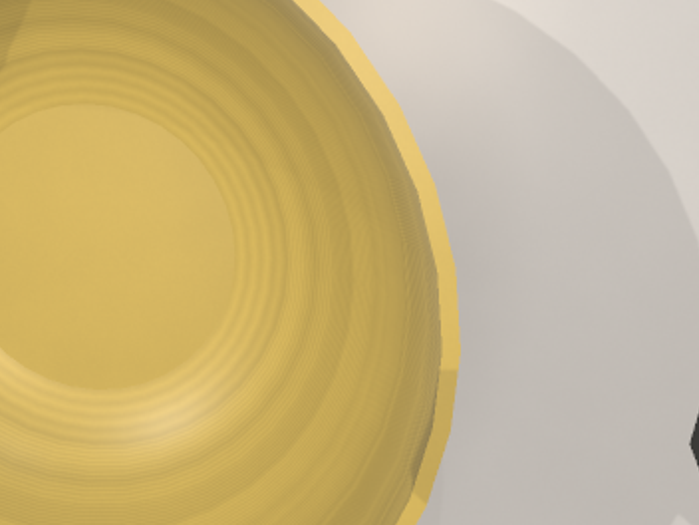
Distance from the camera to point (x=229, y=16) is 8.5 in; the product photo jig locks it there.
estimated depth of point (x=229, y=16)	8.5 in
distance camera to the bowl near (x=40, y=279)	9.9 in
